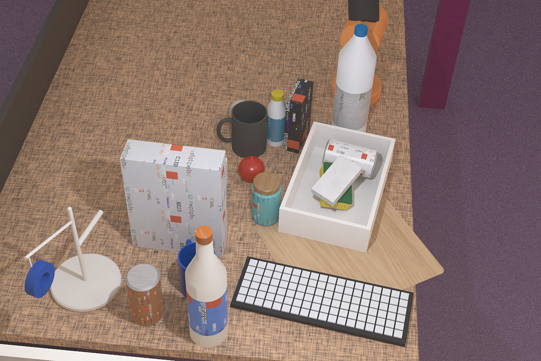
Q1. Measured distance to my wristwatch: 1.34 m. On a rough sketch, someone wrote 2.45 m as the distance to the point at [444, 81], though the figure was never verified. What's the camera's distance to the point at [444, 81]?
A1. 3.38 m.

